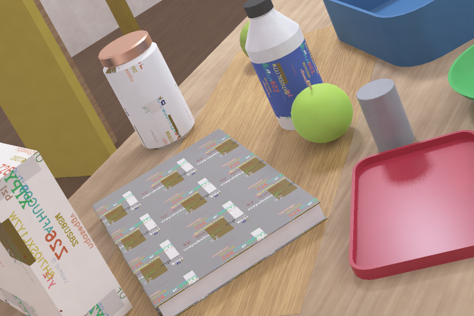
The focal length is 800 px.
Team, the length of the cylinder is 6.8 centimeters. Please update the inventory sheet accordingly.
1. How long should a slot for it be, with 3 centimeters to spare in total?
9.8 centimeters.
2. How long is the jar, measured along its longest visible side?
15 centimeters.
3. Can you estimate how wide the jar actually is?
7.2 centimeters.
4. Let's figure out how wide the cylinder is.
3.7 centimeters.
